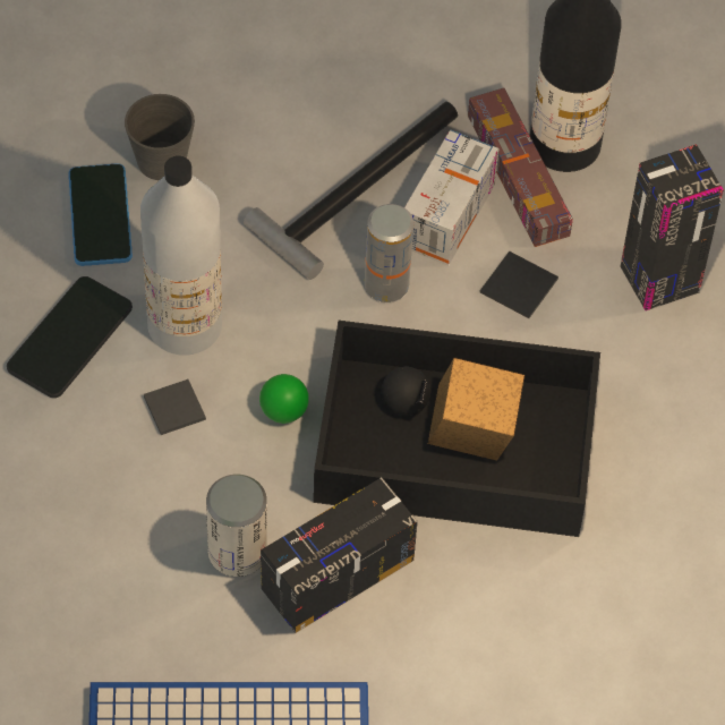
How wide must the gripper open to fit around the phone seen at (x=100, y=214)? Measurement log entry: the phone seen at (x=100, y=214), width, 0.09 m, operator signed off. 0.09 m
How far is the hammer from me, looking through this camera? 4.46 m
